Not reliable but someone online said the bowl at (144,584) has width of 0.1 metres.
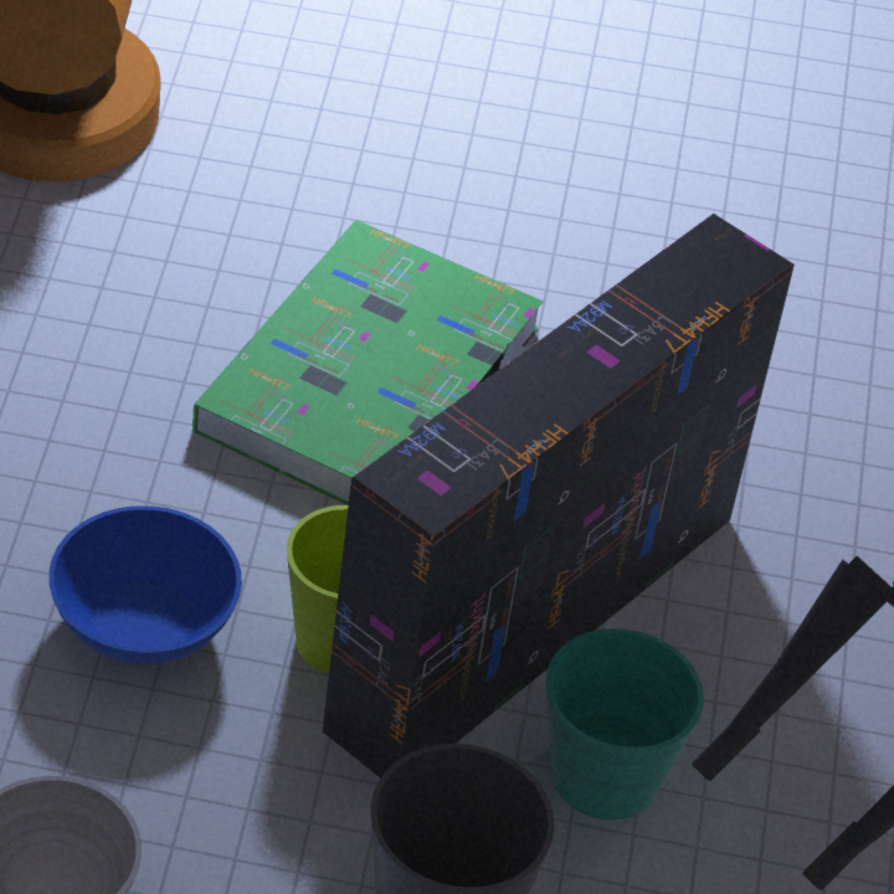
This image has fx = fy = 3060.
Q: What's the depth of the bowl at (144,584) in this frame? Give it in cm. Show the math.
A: Actual size ≈ 10.7 cm
Edges: (49, 584), (241, 584)
Size in pixels = 241 − 49 = 192 px
Depth = focal length × actual size ÷ size in pixels = 3060 × 10.7 ÷ 192 = 170.5 cm
